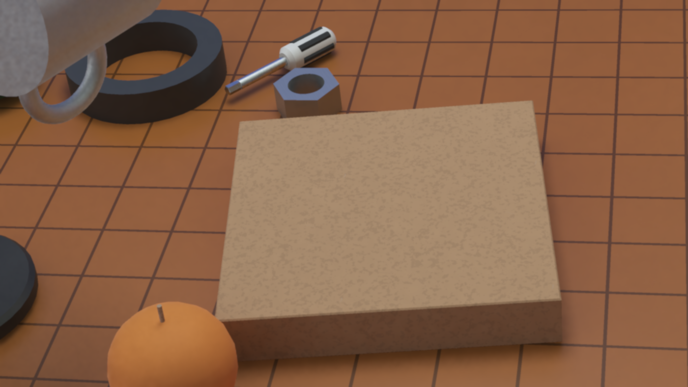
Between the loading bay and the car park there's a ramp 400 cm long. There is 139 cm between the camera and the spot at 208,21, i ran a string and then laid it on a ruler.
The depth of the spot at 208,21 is 139 cm.
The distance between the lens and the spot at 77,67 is 135 cm.
